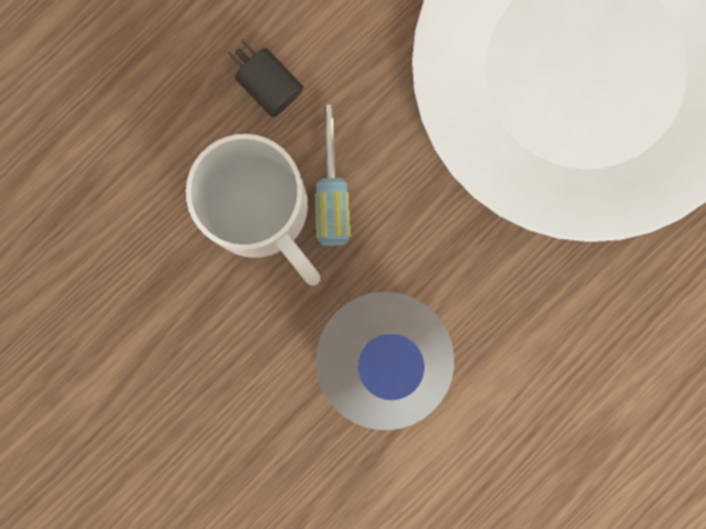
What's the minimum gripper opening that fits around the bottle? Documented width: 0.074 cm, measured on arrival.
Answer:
It looks closer to 0.074 m, so I'd double-check that 0.074 cm.
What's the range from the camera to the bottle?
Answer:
Approximately 0.526 m
